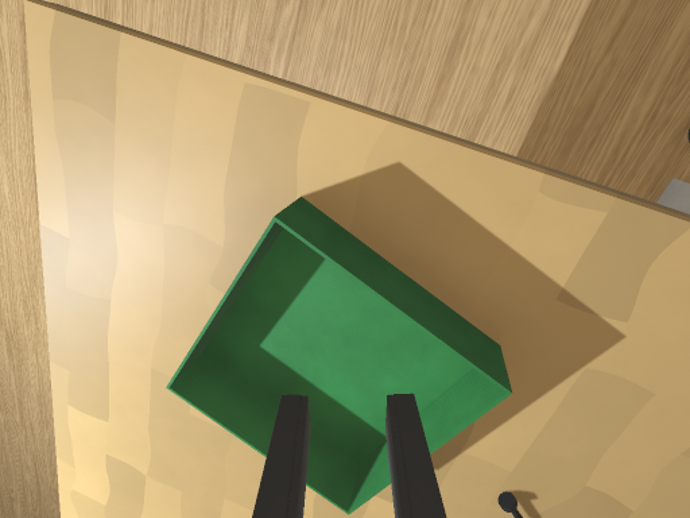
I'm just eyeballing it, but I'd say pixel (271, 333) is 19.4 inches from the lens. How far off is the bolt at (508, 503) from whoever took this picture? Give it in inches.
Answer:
approx. 12.4 inches
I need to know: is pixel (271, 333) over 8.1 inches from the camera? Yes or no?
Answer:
yes
